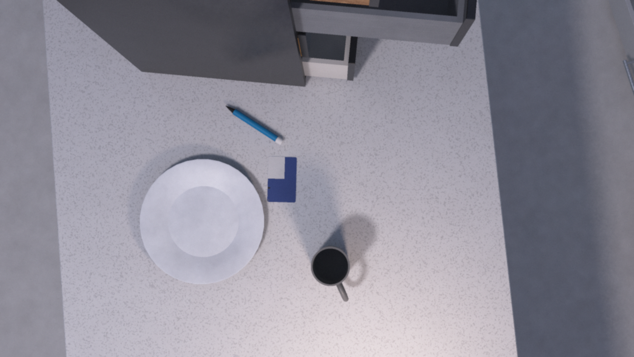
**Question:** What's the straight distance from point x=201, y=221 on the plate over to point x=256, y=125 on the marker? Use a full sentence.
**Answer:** The vector from point x=201, y=221 on the plate to point x=256, y=125 on the marker has a length of 20.8 cm.

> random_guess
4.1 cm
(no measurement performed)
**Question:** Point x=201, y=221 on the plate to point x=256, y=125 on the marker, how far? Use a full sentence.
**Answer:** Going straight from point x=201, y=221 on the plate to point x=256, y=125 on the marker covers 20.8 cm.

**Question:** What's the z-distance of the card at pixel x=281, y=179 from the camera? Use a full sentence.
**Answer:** Relative to the camera, the card at pixel x=281, y=179 sits at a depth of 143.8 cm.

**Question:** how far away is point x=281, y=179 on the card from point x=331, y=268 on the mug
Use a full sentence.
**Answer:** The 3D distance between point x=331, y=268 on the mug and point x=281, y=179 on the card comes to 19.1 cm.

